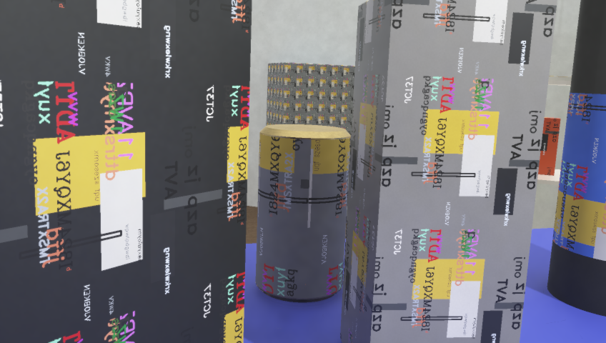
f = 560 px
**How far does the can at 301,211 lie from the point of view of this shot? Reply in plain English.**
Roughly 39 cm.

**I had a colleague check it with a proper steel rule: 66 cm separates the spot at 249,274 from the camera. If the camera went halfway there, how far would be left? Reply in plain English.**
That comes to 33 cm.

